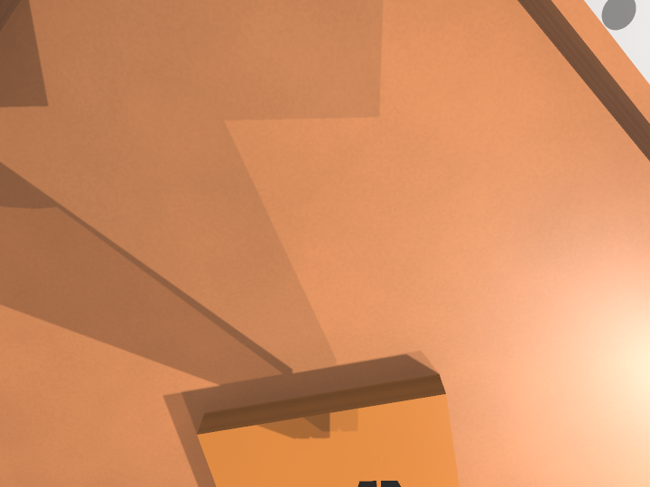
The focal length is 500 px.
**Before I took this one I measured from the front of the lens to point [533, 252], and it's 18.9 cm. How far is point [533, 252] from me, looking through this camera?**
18.9 cm

